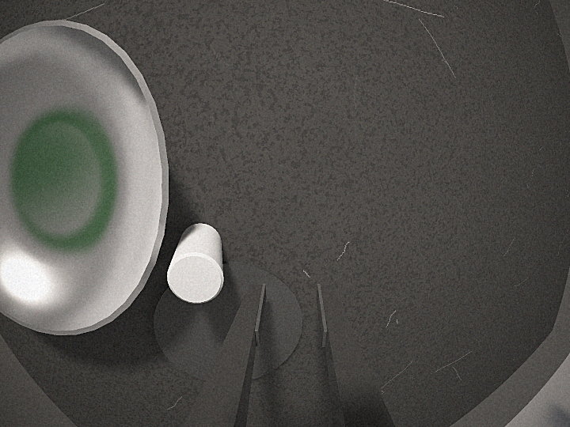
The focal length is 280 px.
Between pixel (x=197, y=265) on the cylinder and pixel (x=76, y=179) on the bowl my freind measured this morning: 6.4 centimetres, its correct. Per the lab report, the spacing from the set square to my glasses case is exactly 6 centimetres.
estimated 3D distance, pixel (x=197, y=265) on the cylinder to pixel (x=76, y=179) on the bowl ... 6.4 centimetres
